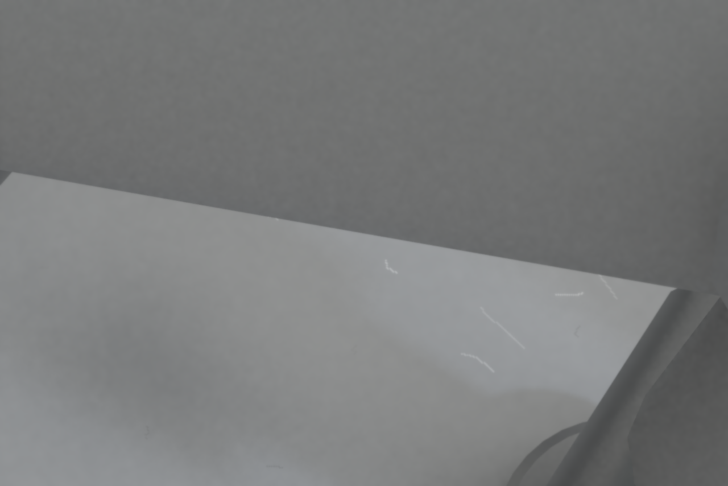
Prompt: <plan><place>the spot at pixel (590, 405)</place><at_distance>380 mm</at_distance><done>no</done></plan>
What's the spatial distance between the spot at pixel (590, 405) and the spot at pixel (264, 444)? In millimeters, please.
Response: 137

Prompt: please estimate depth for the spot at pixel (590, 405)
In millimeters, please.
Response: 510

